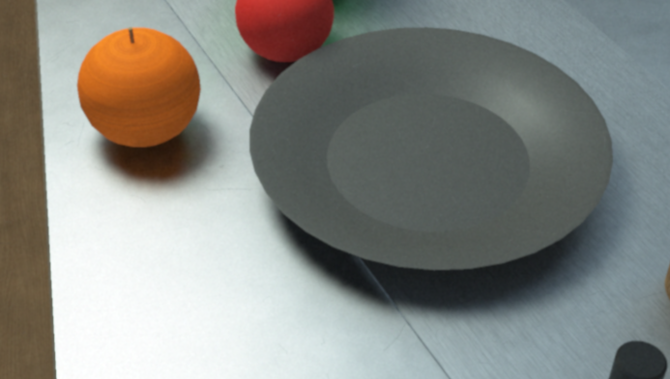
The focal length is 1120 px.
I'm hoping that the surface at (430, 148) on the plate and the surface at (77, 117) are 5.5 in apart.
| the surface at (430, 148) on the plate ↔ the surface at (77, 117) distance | 8.9 in |
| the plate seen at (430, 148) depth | 27.2 in |
